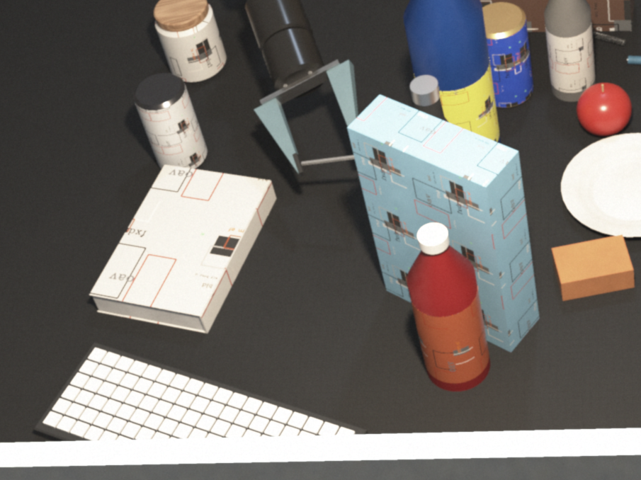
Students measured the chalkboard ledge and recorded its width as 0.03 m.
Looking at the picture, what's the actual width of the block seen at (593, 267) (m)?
Around 0.08 m.
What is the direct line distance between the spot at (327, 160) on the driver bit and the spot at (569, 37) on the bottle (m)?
Around 0.33 m.
